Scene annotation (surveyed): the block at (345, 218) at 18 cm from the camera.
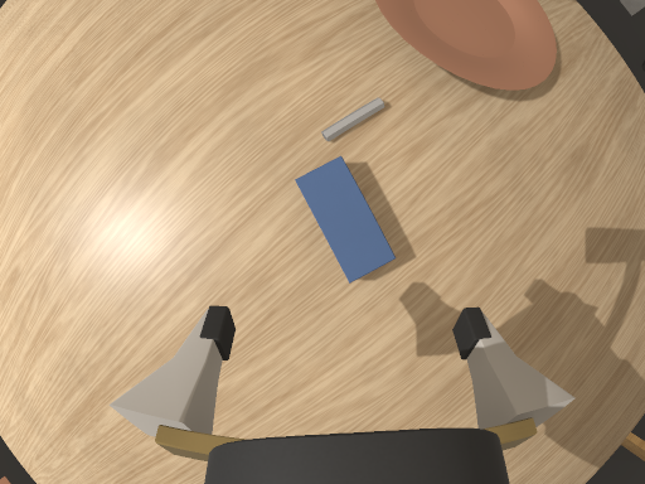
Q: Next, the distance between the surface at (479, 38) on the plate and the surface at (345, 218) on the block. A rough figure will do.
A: 19 cm
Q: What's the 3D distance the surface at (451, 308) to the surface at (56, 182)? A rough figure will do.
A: 34 cm
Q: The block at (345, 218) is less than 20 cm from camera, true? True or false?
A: true
